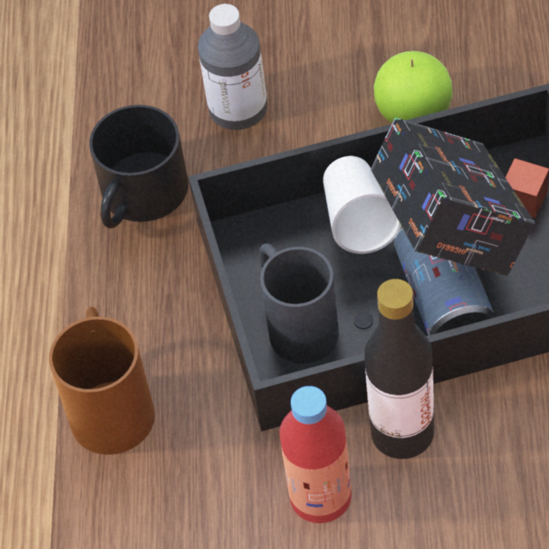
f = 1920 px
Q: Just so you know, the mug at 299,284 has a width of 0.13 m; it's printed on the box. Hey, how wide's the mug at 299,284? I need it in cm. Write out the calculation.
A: Real span ≈ 13.0 cm (your figure)
There's nothing to calculate: the width is 13.0 cm.
